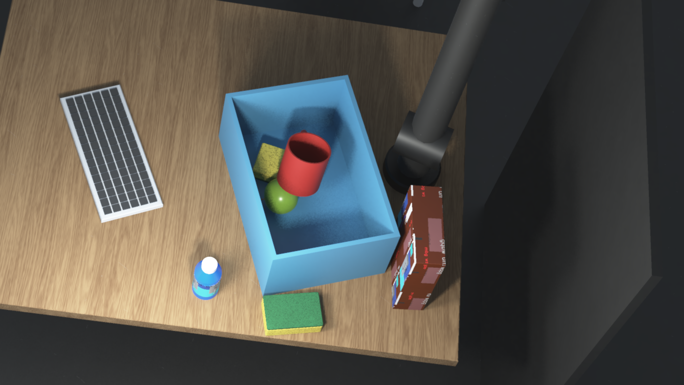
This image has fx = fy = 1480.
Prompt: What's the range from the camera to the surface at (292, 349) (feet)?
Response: Close to 12.4 ft.

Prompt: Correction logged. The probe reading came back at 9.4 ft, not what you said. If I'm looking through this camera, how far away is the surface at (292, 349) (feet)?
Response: 9.4 ft.

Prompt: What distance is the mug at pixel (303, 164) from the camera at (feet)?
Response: The depth is 7.3 ft.

